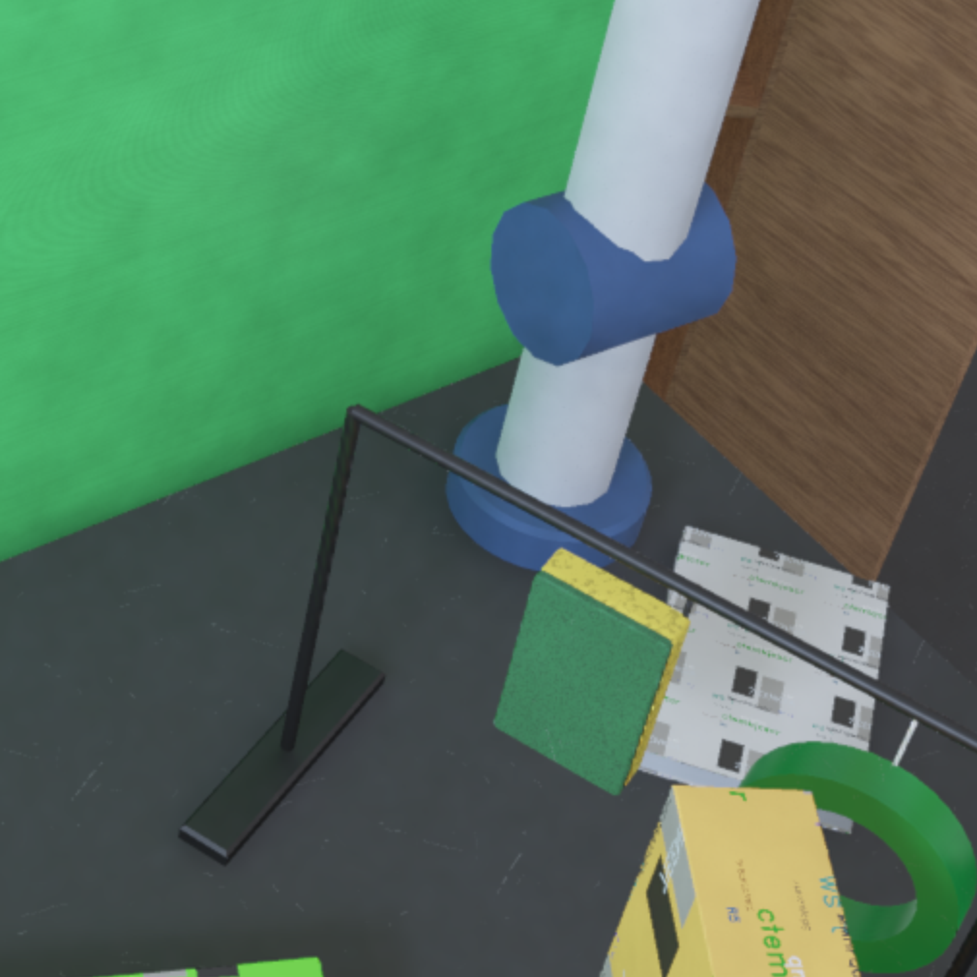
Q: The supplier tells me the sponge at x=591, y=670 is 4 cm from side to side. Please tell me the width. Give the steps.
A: Physical span ≈ 4.0 cm (given)
No estimate is needed, so the answer is 4.0 cm.
